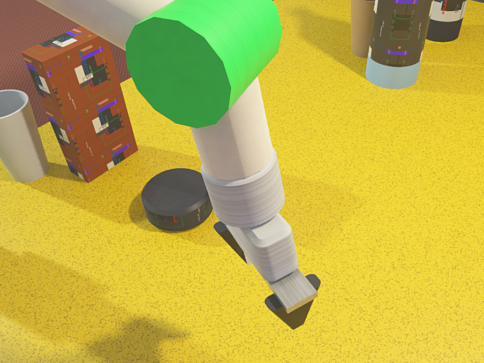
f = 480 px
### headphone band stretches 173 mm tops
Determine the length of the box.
180 mm.

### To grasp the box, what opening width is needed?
96 mm.

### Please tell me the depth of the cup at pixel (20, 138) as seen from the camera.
604 mm.

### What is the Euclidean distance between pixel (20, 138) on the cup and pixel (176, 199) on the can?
218 mm.

